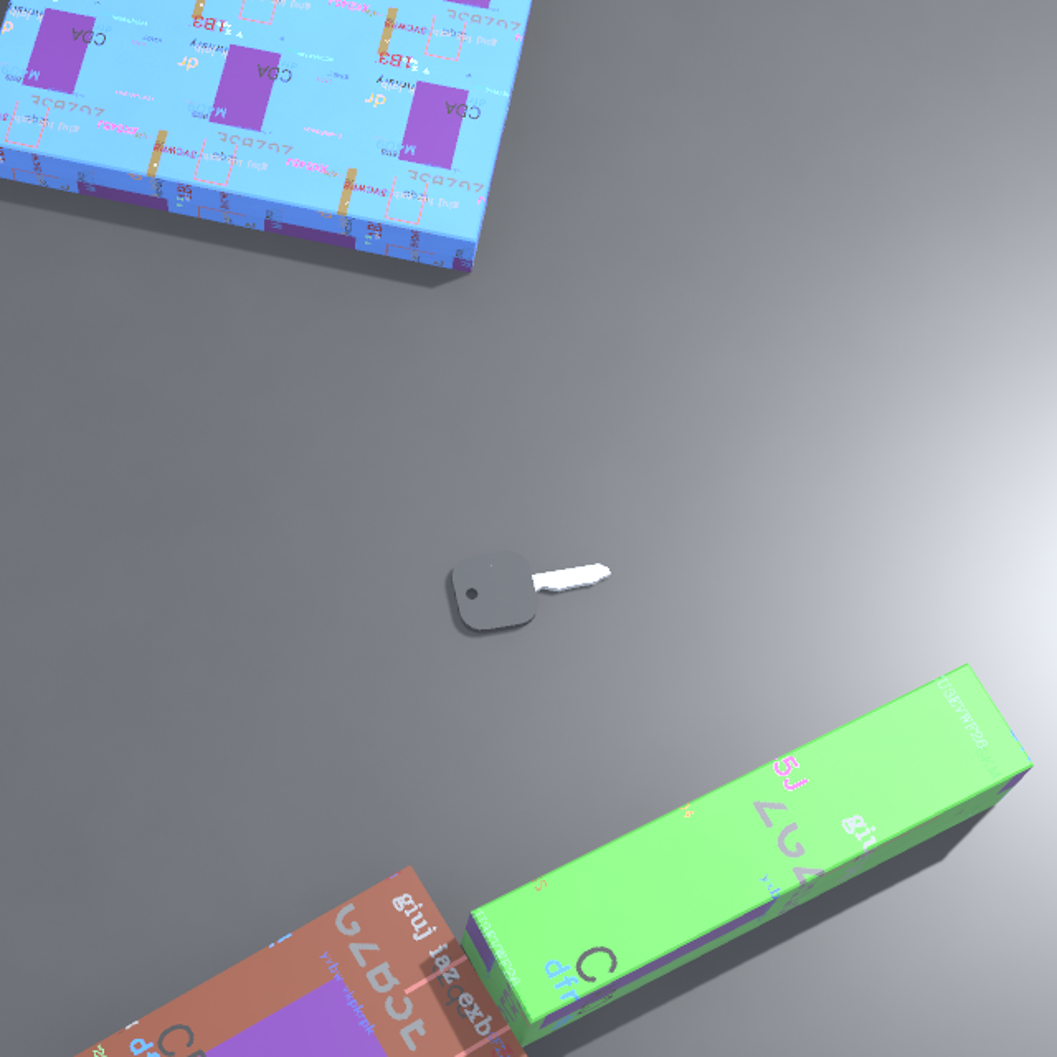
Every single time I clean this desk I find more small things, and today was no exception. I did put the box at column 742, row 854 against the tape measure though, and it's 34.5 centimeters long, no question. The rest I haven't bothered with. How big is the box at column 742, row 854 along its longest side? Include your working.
Real size = 34.5 cm (given)
There's nothing to calculate: the length is 34.5 cm.
